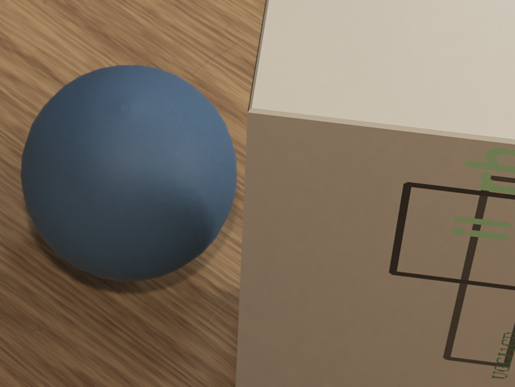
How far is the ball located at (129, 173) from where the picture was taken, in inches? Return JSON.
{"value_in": 21.8}
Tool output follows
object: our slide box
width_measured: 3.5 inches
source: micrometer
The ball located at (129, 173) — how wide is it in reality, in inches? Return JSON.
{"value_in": 2.6}
